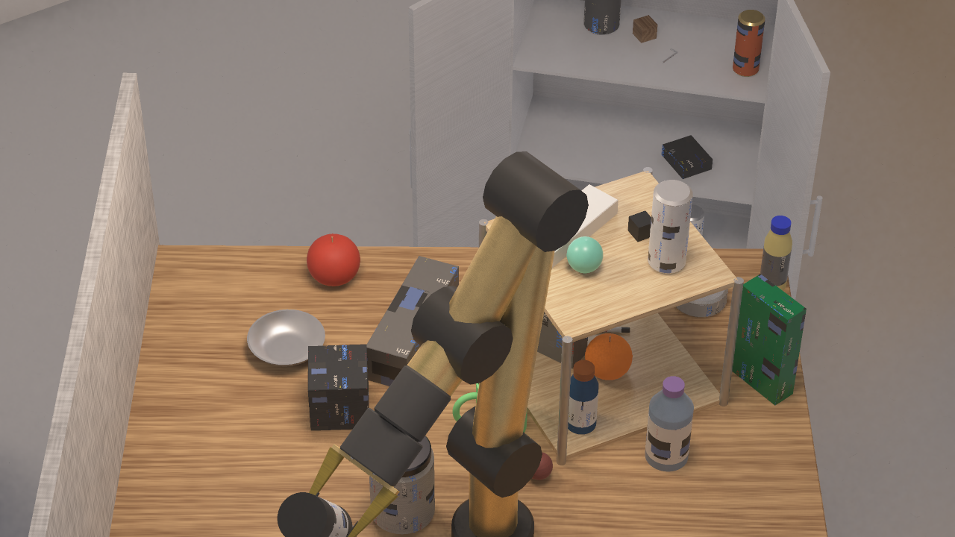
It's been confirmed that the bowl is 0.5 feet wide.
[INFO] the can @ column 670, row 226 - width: 0.2 feet
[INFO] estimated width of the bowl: 0.5 feet
